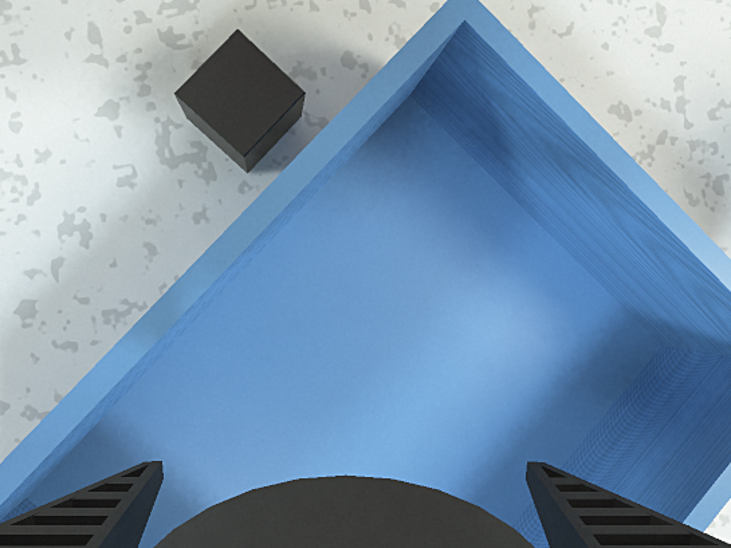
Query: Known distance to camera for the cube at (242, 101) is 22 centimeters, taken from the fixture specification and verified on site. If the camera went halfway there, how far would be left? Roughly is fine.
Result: 11 centimeters
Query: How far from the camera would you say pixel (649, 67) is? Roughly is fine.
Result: 28 centimeters
